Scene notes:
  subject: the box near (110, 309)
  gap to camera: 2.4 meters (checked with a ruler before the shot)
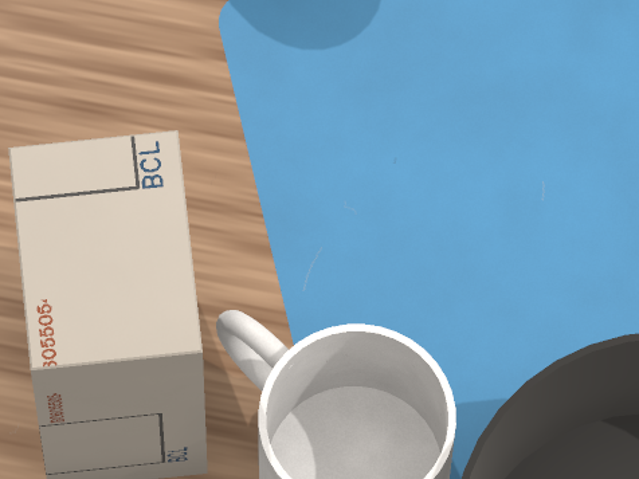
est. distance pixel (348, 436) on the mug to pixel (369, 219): 0.12 meters
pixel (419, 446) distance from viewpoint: 2.59 meters
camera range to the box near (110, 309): 2.4 meters
